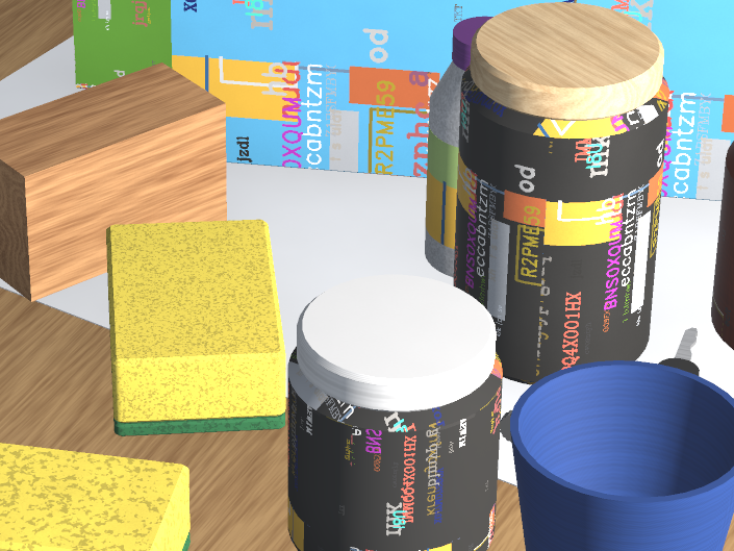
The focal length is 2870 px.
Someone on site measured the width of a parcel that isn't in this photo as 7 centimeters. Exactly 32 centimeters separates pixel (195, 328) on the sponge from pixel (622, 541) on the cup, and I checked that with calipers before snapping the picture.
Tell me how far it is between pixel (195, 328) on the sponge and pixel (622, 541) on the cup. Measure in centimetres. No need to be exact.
32
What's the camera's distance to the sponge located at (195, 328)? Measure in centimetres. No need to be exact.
155
